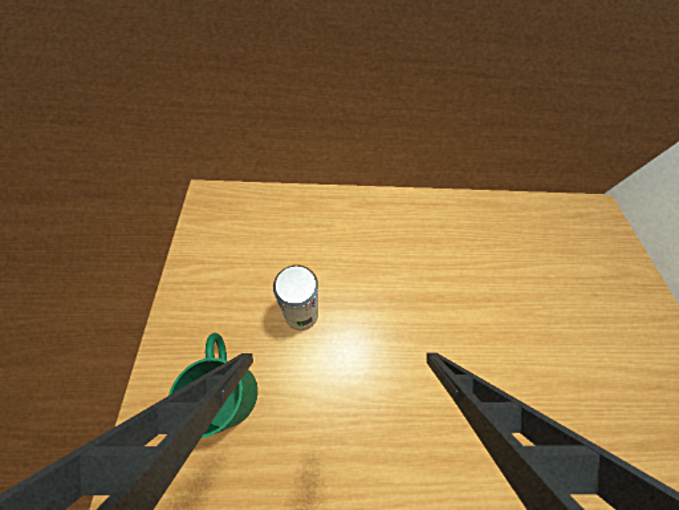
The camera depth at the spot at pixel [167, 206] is 134.4 cm.
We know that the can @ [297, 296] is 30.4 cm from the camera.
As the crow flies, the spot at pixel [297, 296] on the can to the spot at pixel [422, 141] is 169 cm.
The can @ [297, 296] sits 30.4 cm from the camera.
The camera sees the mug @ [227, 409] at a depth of 36 cm.
